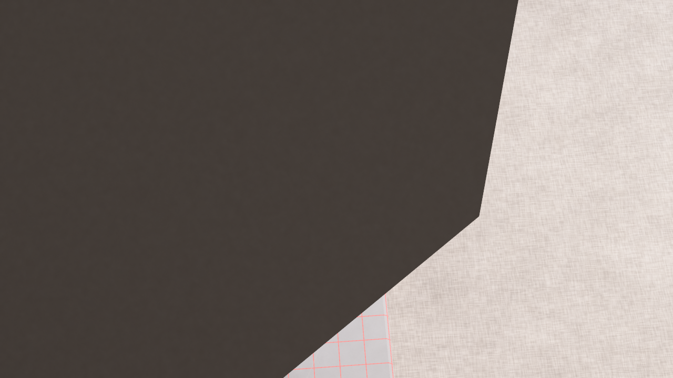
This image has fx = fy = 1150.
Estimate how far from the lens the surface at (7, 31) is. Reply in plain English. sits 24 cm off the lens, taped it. It's 24 cm.
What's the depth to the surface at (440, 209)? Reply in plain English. It's 50.6 cm away.
